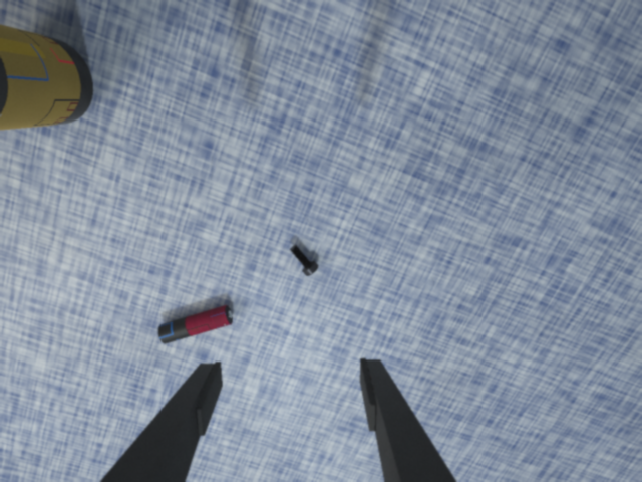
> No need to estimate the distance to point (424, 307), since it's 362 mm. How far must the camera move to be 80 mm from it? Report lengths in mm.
282 mm.
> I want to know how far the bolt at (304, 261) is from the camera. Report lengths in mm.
About 336 mm.
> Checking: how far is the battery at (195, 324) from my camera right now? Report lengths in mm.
About 344 mm.
